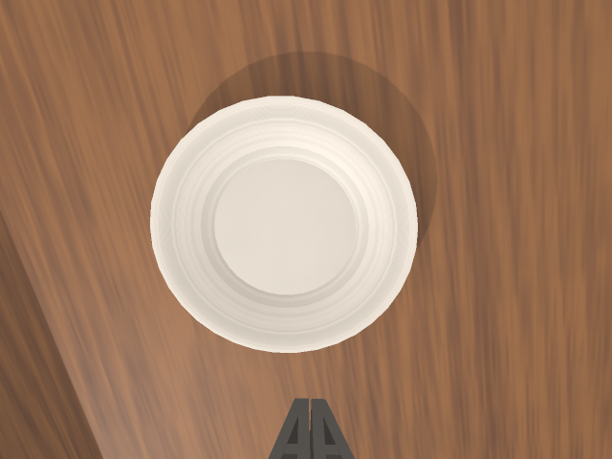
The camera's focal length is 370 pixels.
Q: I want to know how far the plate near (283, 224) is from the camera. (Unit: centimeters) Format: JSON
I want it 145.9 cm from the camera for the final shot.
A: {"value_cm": 23.8}
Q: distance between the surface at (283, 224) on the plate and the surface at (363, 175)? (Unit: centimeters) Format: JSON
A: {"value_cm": 5.9}
